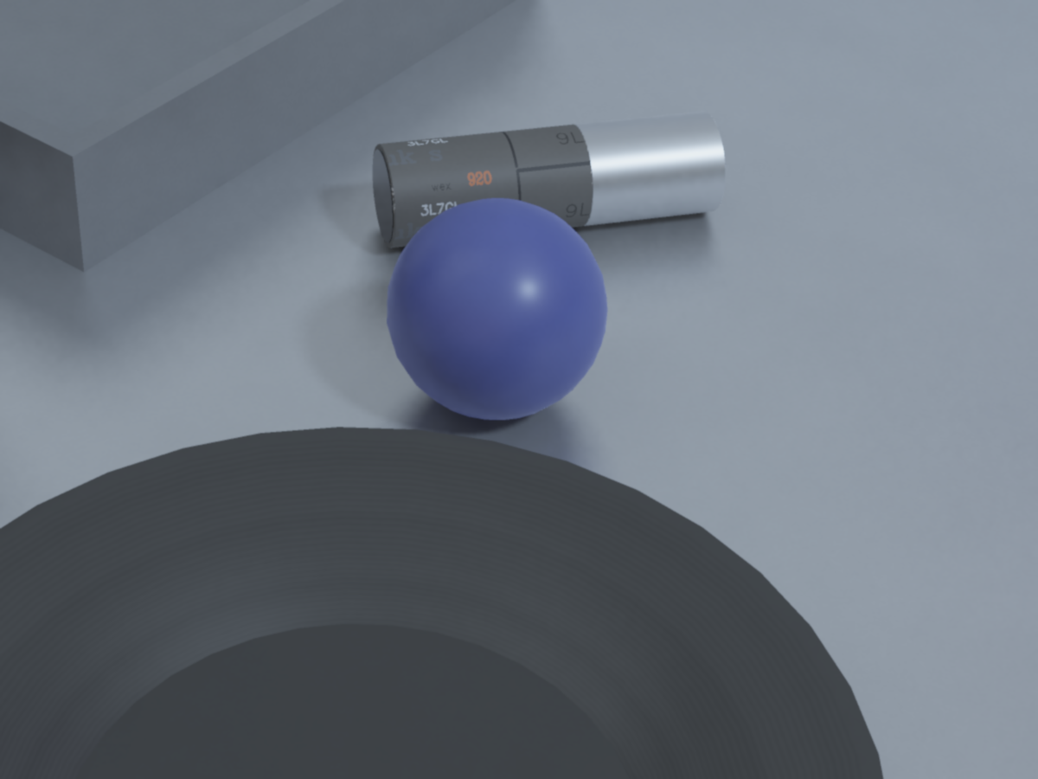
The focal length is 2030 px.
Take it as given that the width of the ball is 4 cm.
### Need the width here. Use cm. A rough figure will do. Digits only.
4

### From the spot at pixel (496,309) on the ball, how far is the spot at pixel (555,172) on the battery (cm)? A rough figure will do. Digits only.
7

